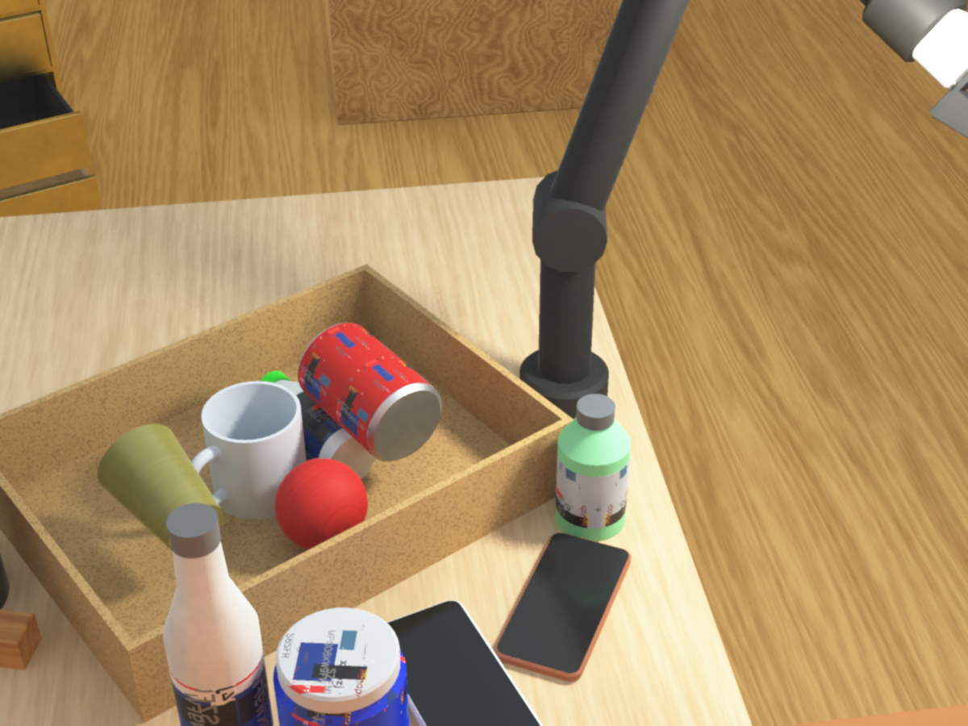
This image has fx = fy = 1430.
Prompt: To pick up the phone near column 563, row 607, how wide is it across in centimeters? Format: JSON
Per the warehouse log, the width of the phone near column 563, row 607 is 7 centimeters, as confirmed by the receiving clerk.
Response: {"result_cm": 7}

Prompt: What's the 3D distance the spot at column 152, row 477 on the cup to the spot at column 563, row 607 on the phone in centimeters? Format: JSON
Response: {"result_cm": 33}

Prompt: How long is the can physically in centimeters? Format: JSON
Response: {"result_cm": 13}

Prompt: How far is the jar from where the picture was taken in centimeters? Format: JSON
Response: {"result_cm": 91}

